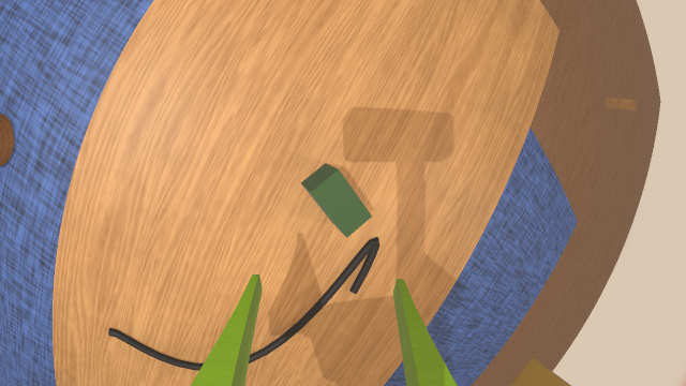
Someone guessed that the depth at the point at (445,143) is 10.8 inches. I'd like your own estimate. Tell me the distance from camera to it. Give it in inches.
9.6 inches
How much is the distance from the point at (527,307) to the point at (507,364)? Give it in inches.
93 inches
